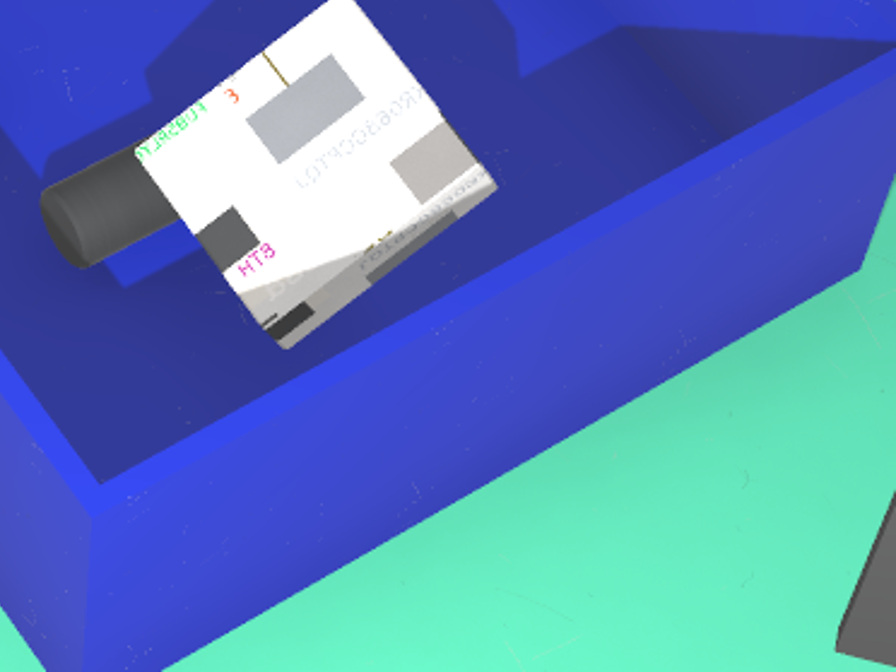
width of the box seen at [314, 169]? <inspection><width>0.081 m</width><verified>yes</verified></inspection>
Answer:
0.081 m
